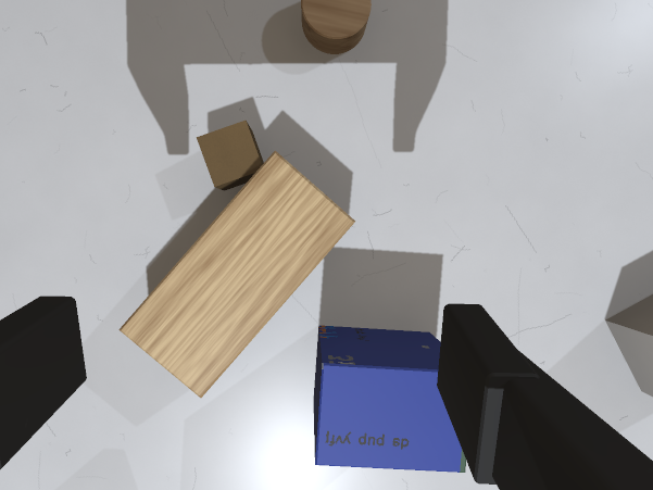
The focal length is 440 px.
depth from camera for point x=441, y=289 25.6 cm
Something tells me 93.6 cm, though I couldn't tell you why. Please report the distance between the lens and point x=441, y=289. 25.6 cm
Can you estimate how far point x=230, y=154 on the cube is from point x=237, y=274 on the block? 6.1 cm
